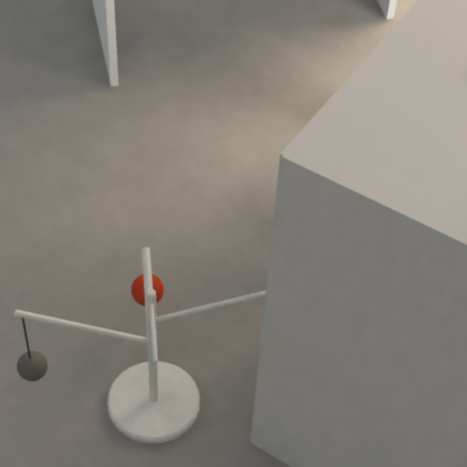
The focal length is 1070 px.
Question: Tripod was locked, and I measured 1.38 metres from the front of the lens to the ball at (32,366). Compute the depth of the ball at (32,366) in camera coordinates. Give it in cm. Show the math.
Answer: Distance ≈ 138.0 cm (your figure)
There's nothing to calculate: the depth is 138.0 cm.
